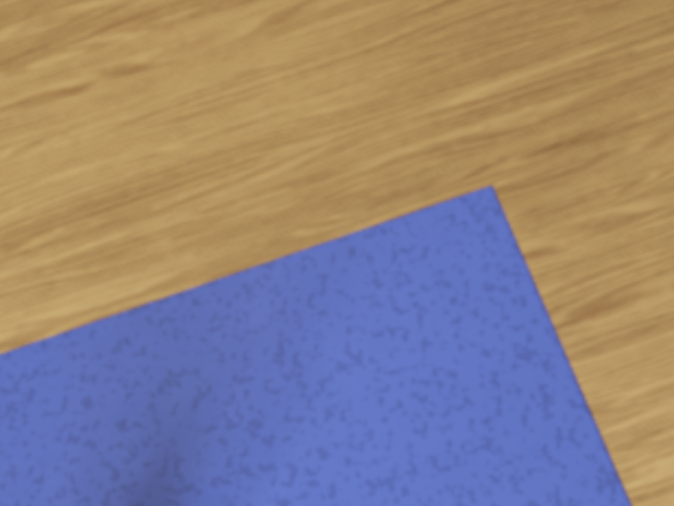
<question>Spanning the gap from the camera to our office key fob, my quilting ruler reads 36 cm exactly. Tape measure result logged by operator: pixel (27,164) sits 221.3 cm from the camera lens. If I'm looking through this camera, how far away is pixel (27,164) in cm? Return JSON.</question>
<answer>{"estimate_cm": 221.3}</answer>
